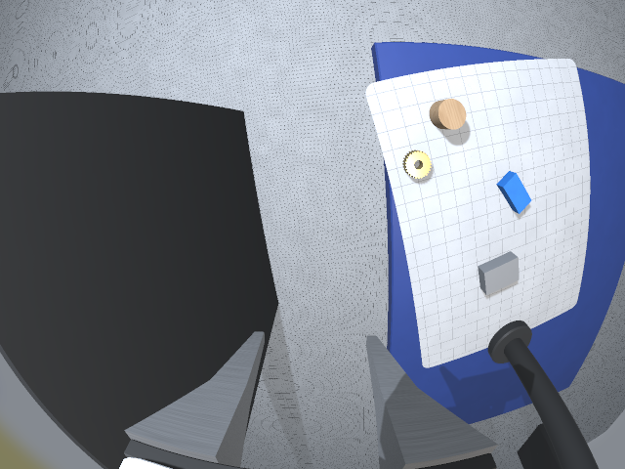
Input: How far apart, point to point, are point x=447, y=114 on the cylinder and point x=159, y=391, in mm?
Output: ~523 mm
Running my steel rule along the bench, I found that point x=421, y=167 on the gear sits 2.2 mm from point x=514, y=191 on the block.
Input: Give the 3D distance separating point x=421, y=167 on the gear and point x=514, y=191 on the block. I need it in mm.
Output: I think there's been a mix-up: it looks like 138 mm, not 2.2 mm.
